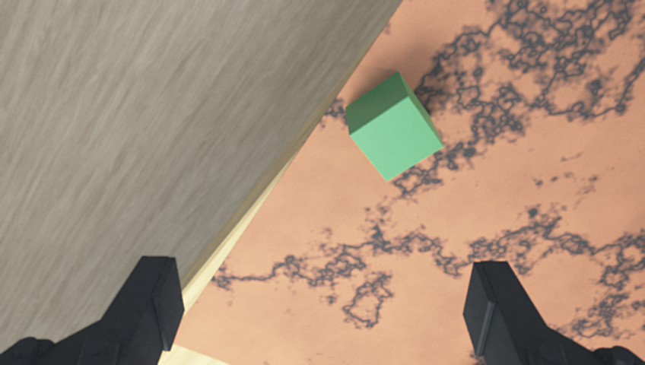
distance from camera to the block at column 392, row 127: 24.2 cm
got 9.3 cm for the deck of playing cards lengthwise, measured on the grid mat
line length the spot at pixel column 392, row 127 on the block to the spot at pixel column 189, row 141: 98.7 cm
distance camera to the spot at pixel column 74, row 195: 123.9 cm
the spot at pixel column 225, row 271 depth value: 33.9 cm
